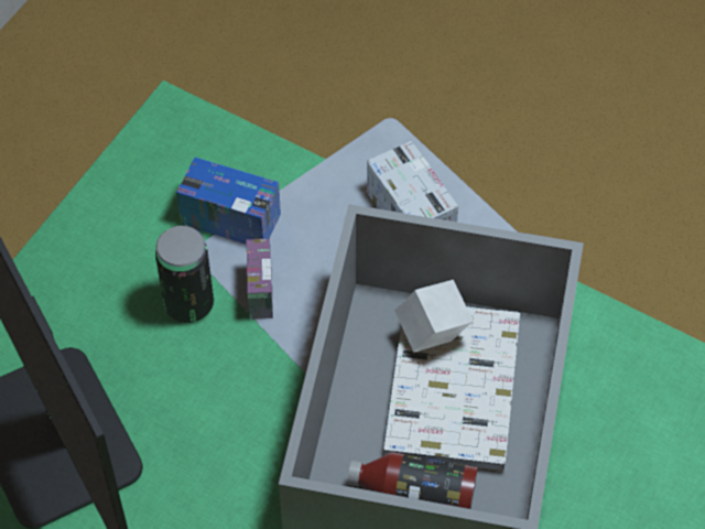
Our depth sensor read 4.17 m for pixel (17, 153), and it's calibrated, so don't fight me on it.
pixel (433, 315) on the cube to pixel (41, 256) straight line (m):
0.67
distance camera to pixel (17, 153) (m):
4.17
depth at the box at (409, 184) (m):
2.88
